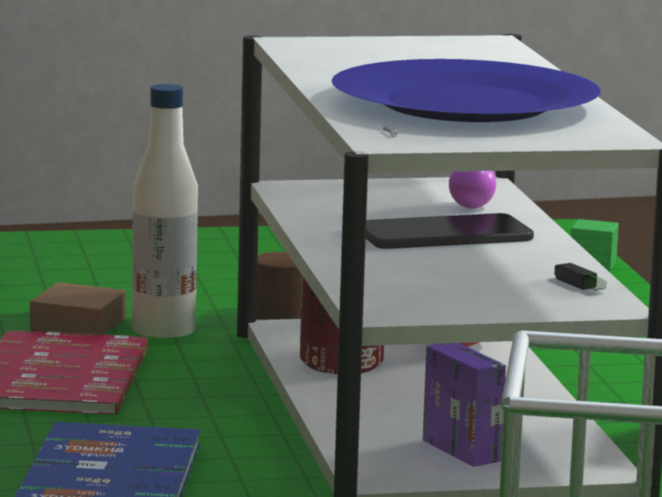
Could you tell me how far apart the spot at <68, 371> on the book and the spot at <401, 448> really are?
0.34m
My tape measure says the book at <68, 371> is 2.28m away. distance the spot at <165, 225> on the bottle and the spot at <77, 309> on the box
0.11m
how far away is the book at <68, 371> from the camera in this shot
2.28m
